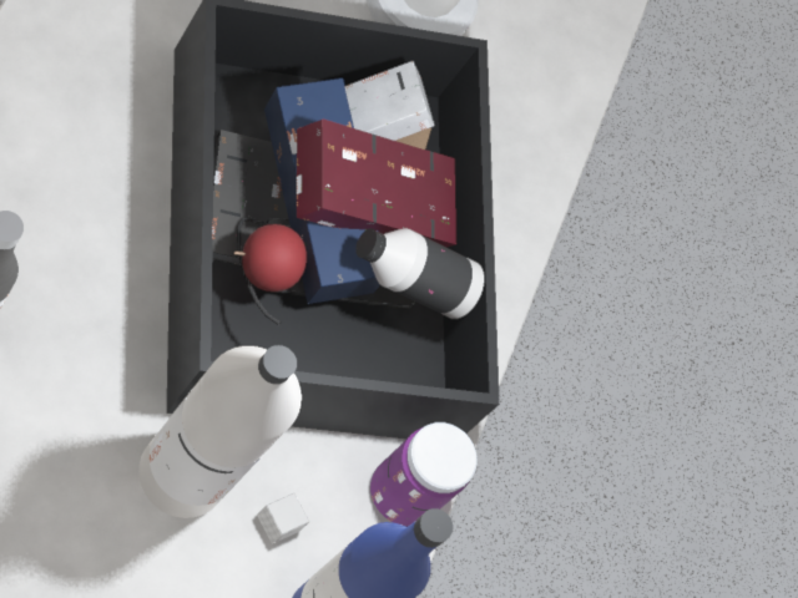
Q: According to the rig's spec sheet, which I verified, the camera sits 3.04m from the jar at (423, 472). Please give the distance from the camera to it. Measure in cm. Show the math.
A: Depth ≈ 304.0 cm, as given
There's nothing to calculate: the depth is 304.0 cm.
